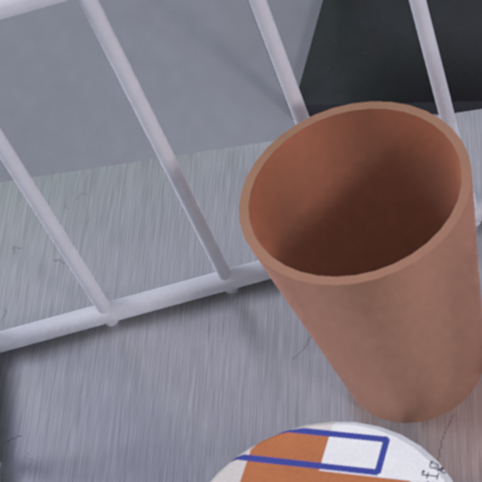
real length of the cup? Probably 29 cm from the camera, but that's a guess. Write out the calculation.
Depth ≈ 46.8 cm
Opposite edges: (305, 120), (481, 376)
Span in the image = √((481 − 305)² + (376 − 120)²) = 311 px
Focal length ≈ 1440 px
Physical span = depth × span in the image ÷ focal length = 46.8 × 311 ÷ 1440 = 10.1 cm
